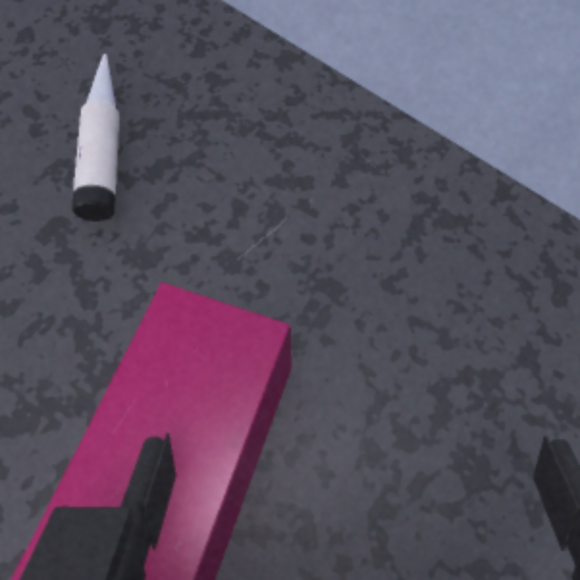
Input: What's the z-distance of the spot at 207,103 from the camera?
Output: 28 cm
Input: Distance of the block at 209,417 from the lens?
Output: 16 cm
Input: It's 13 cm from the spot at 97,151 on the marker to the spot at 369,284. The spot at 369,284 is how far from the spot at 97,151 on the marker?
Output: 13 cm
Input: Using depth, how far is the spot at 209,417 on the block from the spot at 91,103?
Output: 16 cm
